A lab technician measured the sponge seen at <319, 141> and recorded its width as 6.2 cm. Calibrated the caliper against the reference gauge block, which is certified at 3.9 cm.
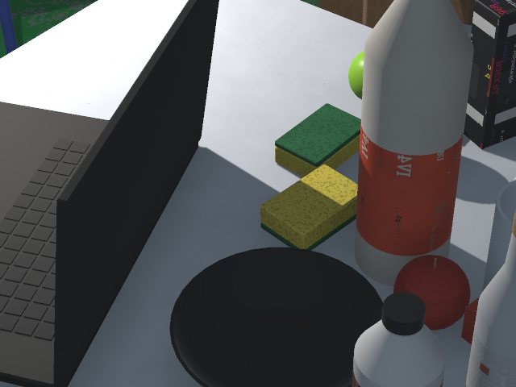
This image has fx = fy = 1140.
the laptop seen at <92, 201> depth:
85.9 cm
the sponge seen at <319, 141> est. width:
6.2 cm
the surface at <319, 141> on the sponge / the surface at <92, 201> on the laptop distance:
35.9 cm
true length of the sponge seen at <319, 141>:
9.3 cm
